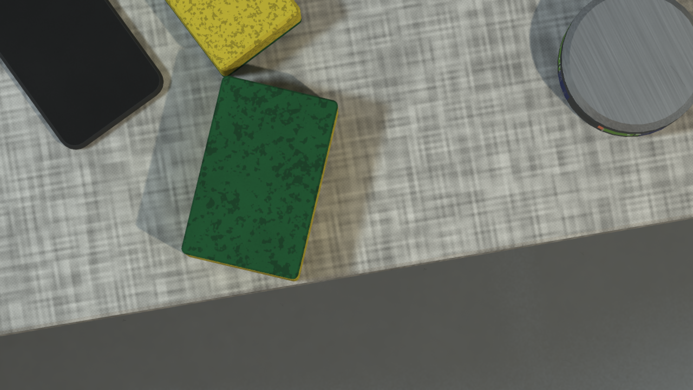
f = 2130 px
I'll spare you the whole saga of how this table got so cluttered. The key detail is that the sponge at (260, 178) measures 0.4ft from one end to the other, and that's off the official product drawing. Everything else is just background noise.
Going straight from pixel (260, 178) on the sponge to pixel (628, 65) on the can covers 0.8ft.
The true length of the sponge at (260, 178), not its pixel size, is 0.4ft.
